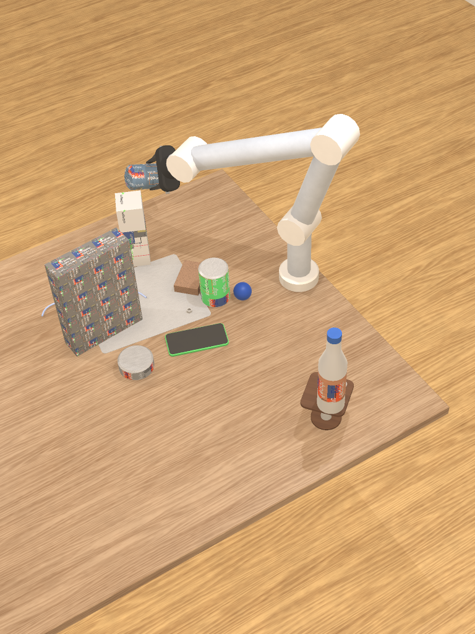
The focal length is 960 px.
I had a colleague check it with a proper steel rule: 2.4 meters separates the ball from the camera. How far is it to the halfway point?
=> 1.2 meters
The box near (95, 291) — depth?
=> 2.23 meters
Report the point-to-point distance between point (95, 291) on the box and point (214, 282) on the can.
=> 0.3 meters
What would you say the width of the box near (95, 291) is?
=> 0.2 meters
